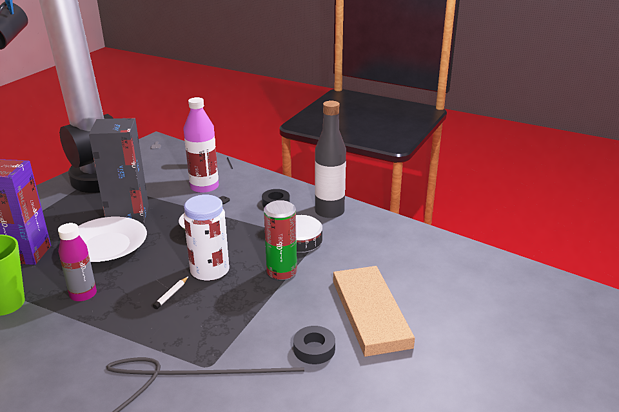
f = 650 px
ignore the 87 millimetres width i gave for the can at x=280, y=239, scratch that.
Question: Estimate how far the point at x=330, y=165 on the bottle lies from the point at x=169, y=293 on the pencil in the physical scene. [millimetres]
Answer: ~386 mm

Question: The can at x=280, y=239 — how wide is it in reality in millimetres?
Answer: ~52 mm

